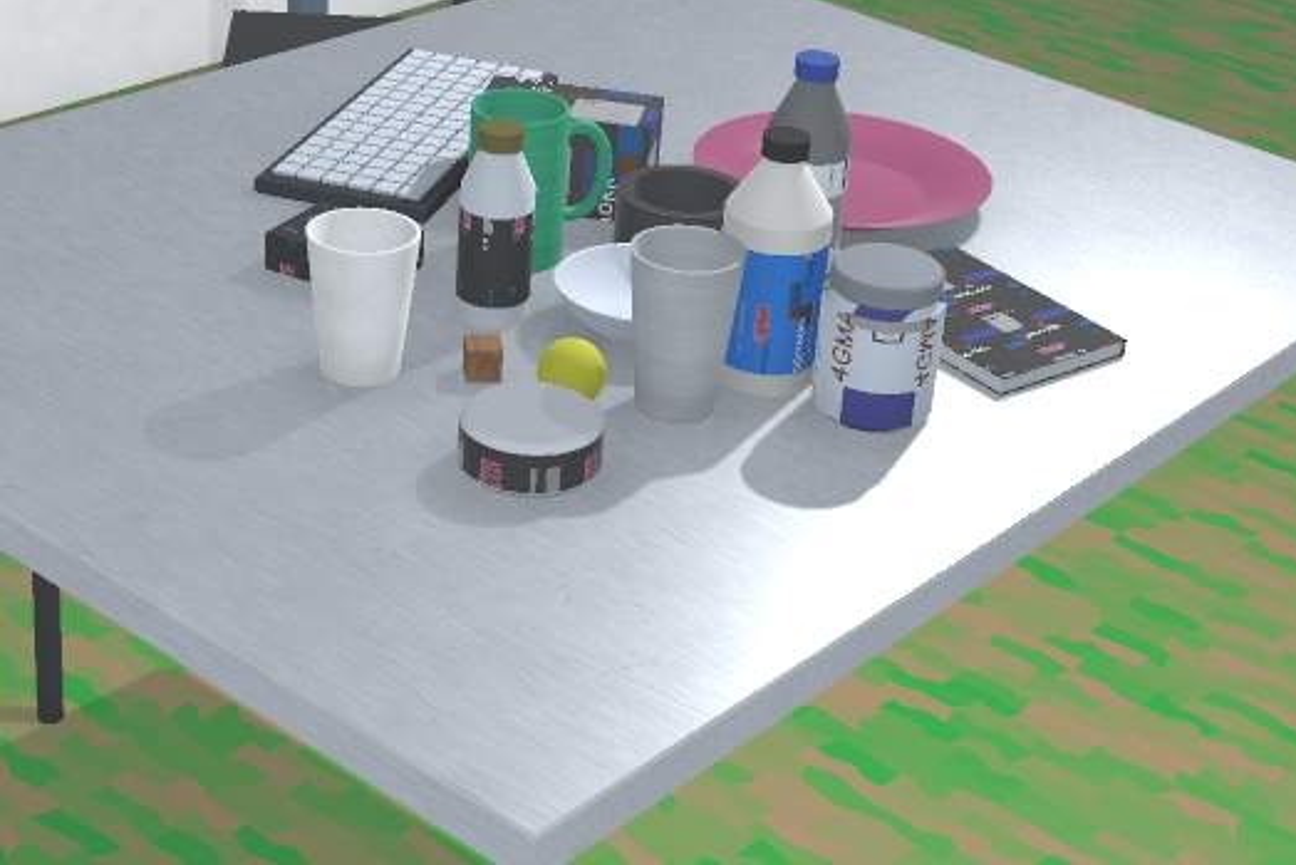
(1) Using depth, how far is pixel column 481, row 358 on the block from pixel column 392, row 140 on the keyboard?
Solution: 0.36 m
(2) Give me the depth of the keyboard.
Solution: 1.83 m
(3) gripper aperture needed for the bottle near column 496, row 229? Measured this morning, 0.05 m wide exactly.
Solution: 0.05 m
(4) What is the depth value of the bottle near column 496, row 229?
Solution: 1.7 m
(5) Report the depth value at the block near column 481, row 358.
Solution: 1.65 m
